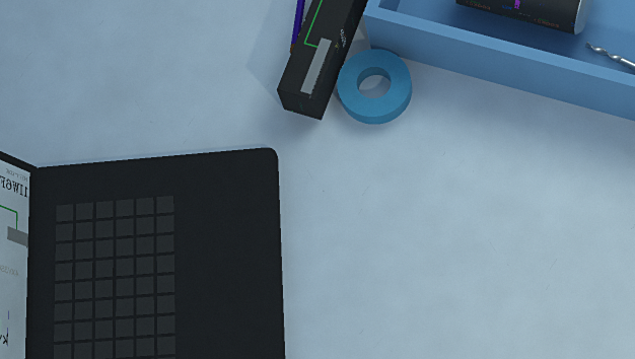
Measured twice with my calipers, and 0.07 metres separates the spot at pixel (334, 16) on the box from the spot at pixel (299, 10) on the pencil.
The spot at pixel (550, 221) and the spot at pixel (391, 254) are 0.16 metres apart.
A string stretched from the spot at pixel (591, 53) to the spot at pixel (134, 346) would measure 0.55 metres.
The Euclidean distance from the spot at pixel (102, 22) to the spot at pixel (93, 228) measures 0.24 metres.
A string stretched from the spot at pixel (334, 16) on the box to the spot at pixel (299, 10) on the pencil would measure 0.07 metres.
